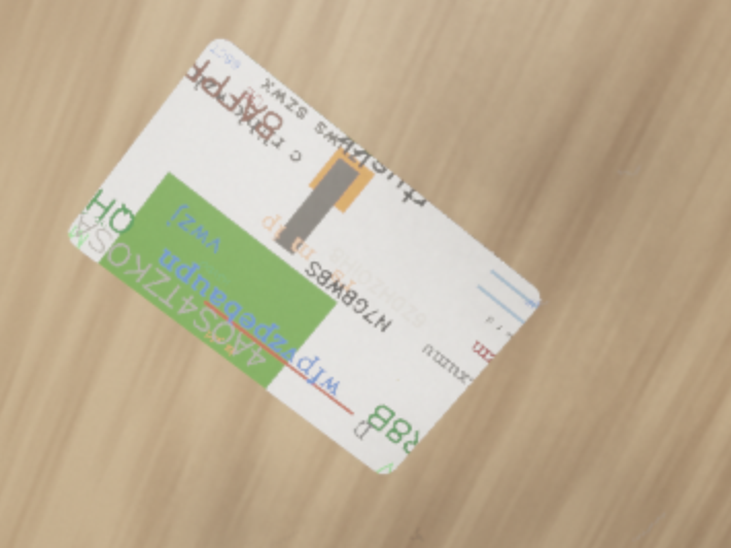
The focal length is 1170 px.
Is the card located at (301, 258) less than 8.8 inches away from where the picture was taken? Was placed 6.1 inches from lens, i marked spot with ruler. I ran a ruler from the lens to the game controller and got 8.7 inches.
yes
